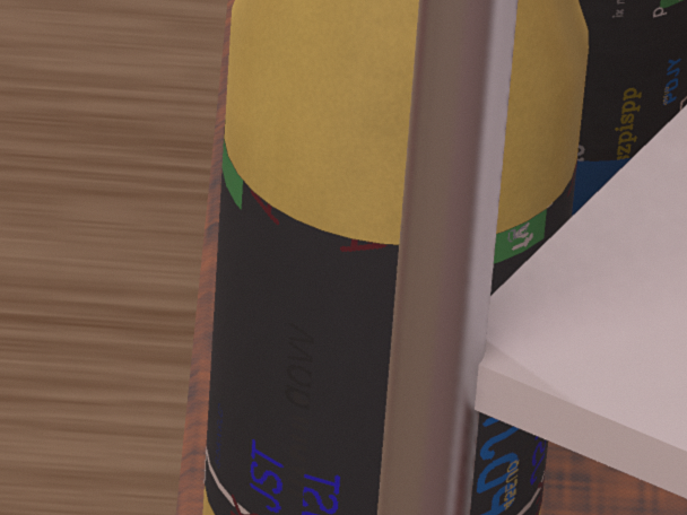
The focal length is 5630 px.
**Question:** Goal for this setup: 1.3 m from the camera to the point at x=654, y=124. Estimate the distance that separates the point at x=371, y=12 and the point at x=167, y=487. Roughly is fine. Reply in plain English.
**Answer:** Looks like 1.22 m.

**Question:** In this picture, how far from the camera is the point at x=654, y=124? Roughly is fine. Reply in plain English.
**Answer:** Roughly 1.13 m.

